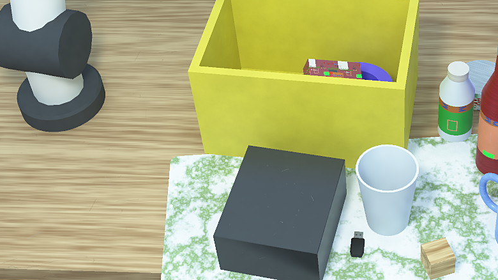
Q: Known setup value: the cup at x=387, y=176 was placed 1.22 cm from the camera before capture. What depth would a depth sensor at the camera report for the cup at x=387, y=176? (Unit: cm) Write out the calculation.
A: 1.22 cm can't be right, so I'll go by the picture.
Physical size ≈ 7.3 cm
Endpoints: (358, 184), (413, 195)
Size in pixels = sqrt((413 - 358)^2 + (195 - 184)^2) = 56 px
Focal length ≈ 940 px
Distance = focal length * physical size / size in pixels = 940 * 7.3 / 56 = 122.5 cm
